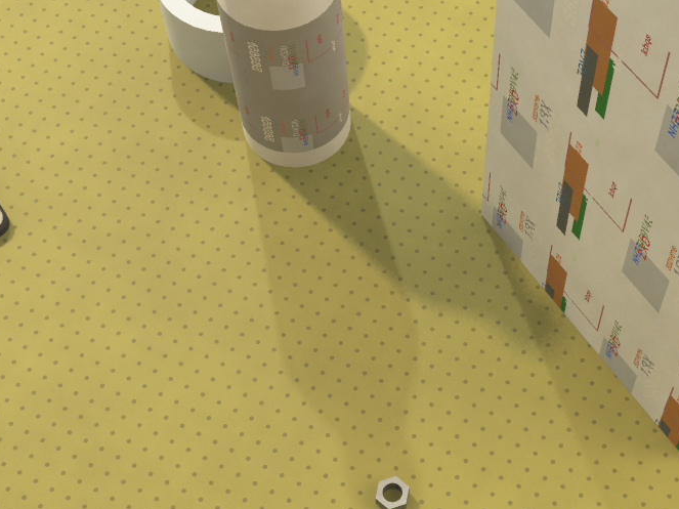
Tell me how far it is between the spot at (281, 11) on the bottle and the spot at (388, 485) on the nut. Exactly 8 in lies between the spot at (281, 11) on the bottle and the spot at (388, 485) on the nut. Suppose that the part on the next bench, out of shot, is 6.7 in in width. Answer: 8 in.
